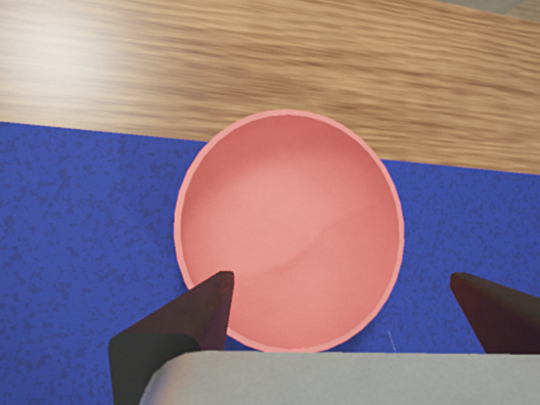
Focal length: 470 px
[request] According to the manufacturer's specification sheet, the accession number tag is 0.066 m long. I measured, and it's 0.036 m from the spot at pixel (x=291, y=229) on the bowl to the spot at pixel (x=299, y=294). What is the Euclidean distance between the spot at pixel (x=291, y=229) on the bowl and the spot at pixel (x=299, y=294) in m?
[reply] 0.036
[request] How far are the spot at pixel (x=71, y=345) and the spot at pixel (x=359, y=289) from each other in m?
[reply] 0.148
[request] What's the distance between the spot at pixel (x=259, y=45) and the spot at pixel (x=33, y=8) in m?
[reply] 0.12
